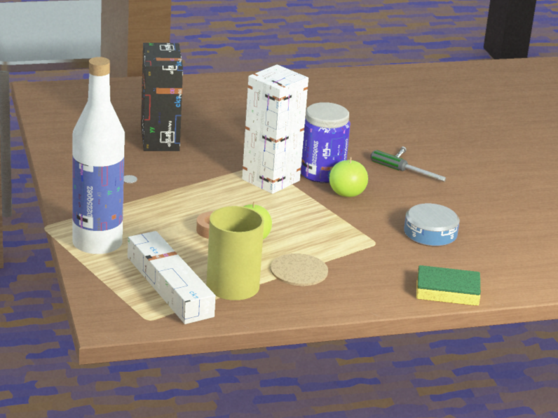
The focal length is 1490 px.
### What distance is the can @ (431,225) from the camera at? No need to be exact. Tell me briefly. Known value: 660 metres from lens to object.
About 2.3 metres, going by the photo. Is 660 metres a typo?

